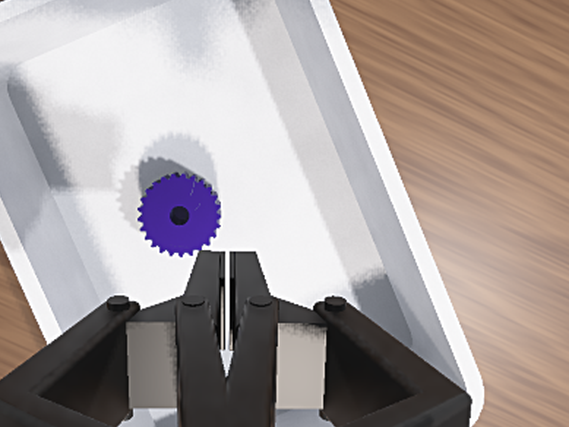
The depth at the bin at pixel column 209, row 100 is 0.26 m.
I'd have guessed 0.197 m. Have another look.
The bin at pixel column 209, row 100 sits 0.26 m from the camera.
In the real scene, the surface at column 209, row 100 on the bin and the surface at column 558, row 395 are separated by 0.208 m, point to point.
